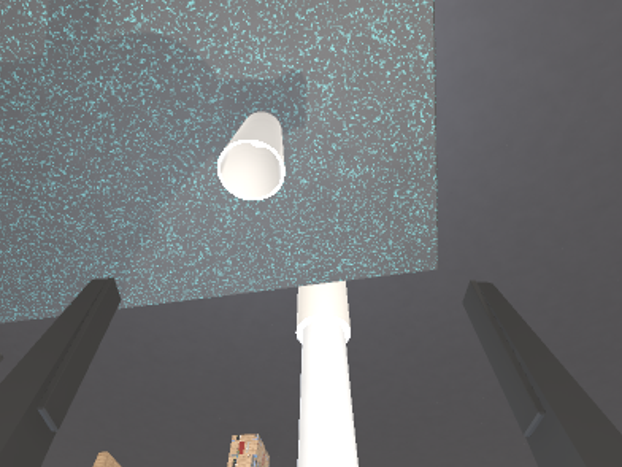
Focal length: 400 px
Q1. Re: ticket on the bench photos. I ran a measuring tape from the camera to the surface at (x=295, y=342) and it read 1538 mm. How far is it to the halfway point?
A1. 769 mm.

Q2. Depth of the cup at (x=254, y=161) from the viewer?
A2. 359 mm.

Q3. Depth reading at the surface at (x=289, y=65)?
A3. 336 mm.

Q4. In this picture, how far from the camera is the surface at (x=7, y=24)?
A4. 315 mm.

